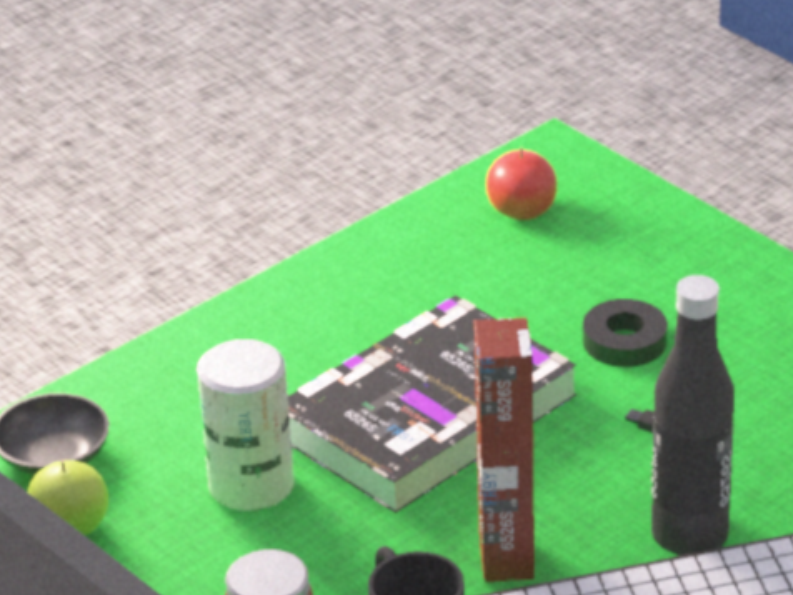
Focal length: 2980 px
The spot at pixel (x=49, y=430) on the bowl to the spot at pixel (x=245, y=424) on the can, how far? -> Approximately 0.7ft
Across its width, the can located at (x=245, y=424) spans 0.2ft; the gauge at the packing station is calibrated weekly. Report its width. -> 0.2ft
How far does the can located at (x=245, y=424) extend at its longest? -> Approximately 0.4ft
